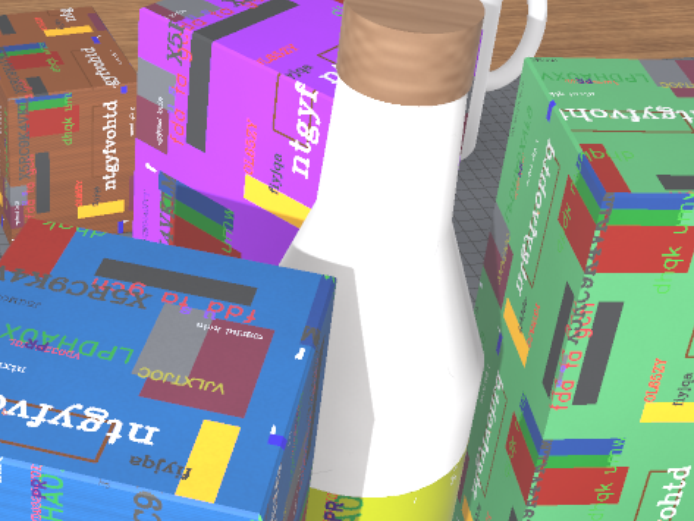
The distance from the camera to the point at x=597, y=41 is 259.3 centimetres.
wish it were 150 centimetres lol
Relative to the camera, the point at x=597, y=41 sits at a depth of 259.3 centimetres.
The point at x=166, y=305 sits 27.6 centimetres from the camera.
